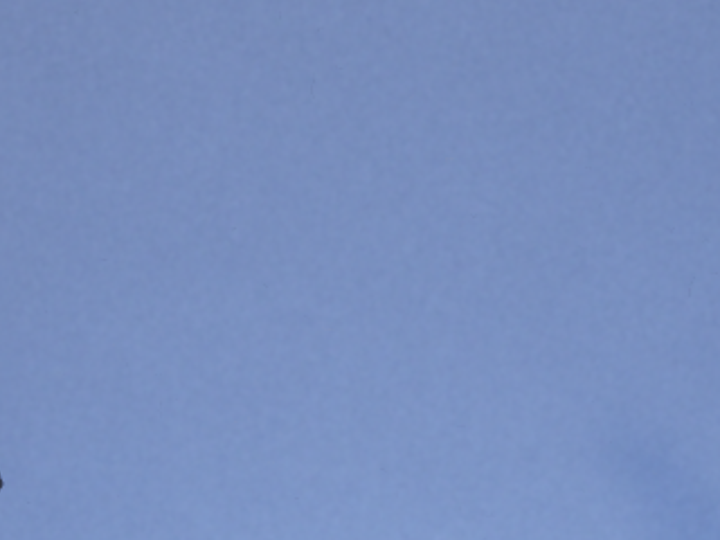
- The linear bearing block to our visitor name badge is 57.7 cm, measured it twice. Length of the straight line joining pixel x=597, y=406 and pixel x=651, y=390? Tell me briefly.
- About 2.4 cm.
